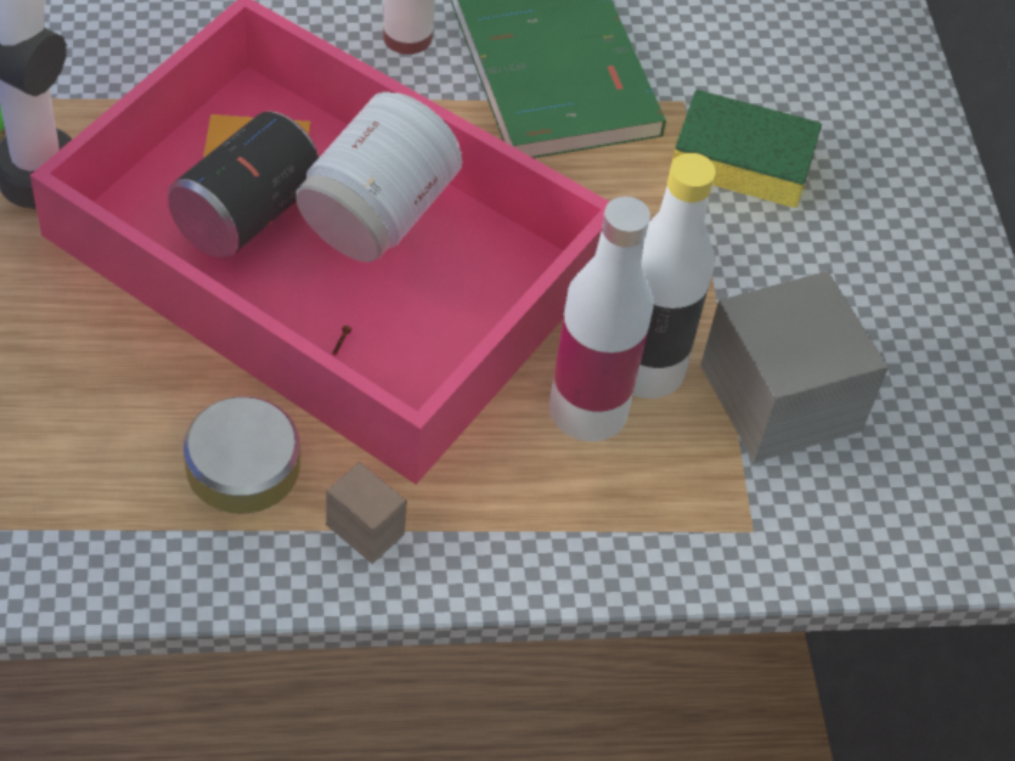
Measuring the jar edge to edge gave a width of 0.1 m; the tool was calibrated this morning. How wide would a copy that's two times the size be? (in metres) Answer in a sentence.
That would be 0.2 m.

